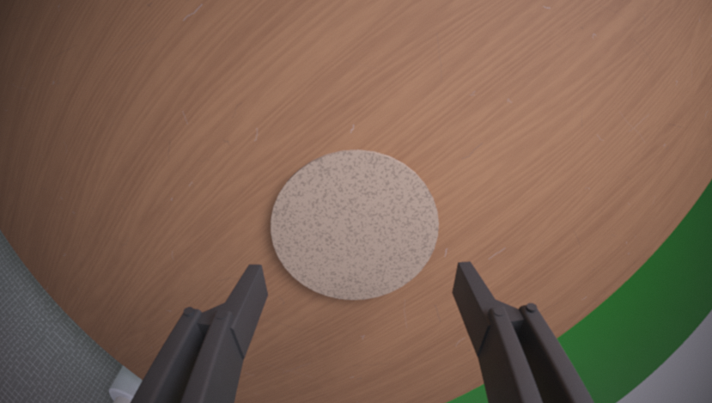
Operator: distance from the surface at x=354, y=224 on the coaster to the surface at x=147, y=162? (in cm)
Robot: 14.1cm
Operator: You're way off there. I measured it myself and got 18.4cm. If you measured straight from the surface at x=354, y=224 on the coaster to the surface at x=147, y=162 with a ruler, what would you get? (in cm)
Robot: 18.4cm
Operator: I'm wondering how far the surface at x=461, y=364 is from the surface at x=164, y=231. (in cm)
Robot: 36.2cm
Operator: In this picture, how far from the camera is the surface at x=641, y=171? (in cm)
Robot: 22.5cm
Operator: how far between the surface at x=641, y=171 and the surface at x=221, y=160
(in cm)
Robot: 41.7cm
